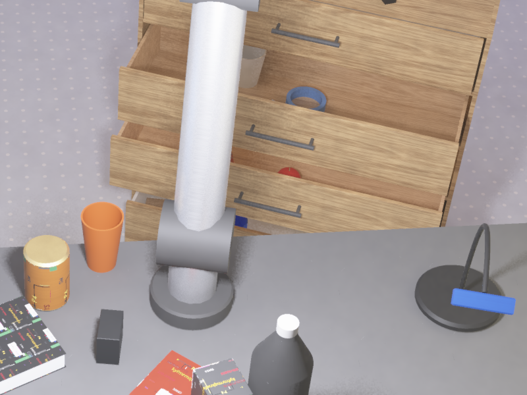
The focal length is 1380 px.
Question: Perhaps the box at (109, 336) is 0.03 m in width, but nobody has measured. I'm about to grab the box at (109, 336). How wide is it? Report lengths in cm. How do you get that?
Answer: Distance from the camera ≈ 216.5 cm
Edge pixels: (97, 335), (122, 338)
Size in the image = sqrt((122 - 97)^2 + (338 - 335)^2) = 25 px
Real size = distance from the camera * size in the image / focal length = 216.5 * 25 / 1380 = 3.9 cm
